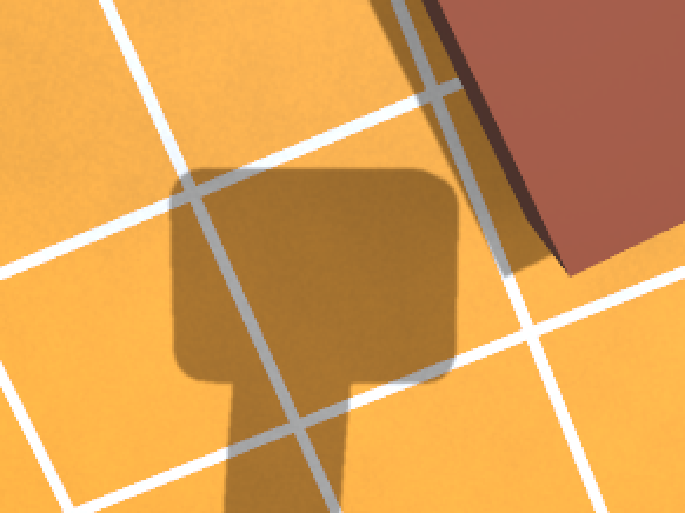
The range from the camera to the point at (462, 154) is 6 in.
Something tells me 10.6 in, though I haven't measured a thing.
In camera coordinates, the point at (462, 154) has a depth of 6 in.
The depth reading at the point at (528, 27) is 4.1 in.
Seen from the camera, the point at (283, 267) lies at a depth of 6.1 in.
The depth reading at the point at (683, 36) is 4.1 in.
